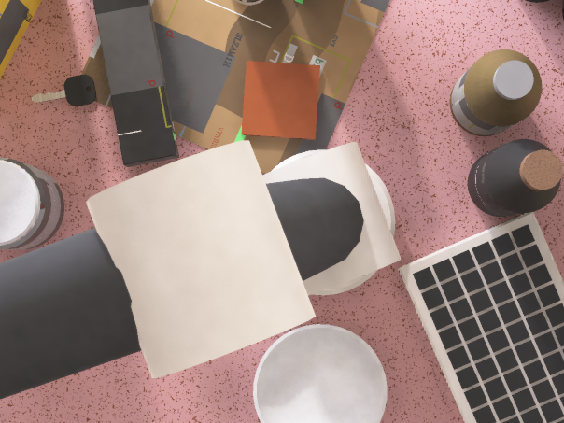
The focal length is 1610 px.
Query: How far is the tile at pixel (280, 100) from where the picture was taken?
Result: Around 1.435 m.
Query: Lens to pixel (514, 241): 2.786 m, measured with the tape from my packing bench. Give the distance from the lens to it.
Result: 2.786 m.
